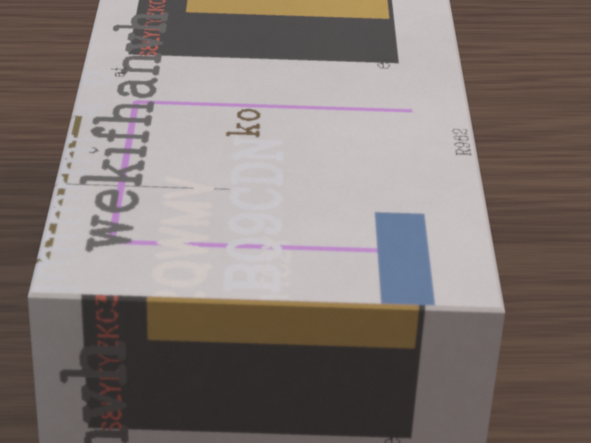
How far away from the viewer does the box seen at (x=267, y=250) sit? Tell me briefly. 34.4 centimetres.
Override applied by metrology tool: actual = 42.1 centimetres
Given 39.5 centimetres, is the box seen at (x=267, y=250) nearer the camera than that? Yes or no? no
